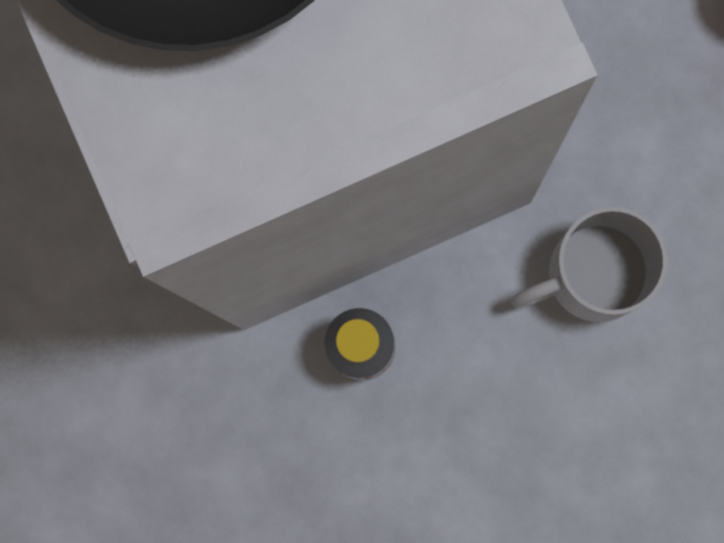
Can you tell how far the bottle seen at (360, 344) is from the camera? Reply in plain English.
The depth of the bottle seen at (360, 344) is 1.219 m.

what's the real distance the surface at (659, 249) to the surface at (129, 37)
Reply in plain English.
The straight-line distance between the surface at (659, 249) and the surface at (129, 37) is 0.555 m.

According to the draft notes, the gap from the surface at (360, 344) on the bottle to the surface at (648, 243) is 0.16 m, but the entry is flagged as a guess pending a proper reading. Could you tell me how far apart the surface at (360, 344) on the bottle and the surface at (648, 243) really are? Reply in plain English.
From the surface at (360, 344) on the bottle to the surface at (648, 243) it is 0.233 m.

